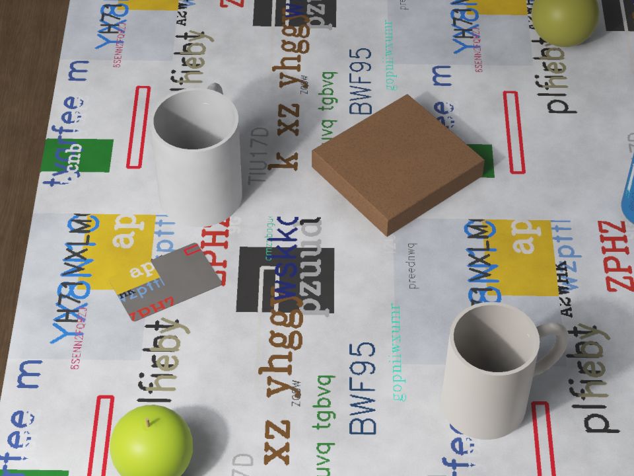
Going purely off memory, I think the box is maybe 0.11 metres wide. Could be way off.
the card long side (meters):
0.08
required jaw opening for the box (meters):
0.12
